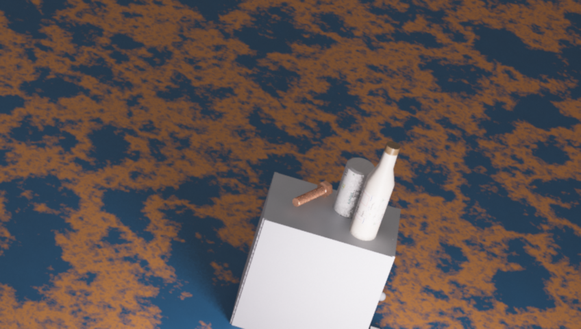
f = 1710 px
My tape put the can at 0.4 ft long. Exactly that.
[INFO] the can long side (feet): 0.4
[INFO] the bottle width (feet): 0.2
